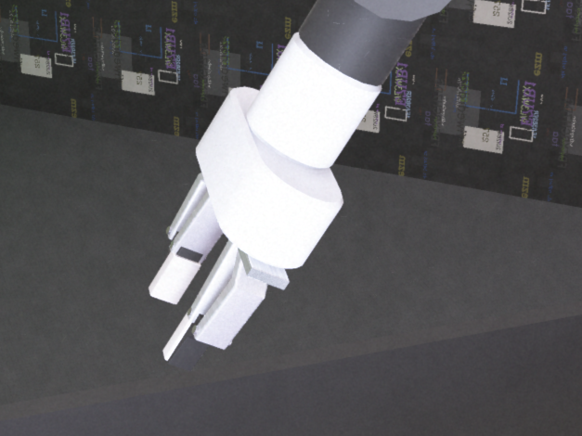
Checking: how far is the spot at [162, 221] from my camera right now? 139.7 inches.
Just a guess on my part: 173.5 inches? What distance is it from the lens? 139.7 inches.
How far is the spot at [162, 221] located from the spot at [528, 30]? 42.4 inches.
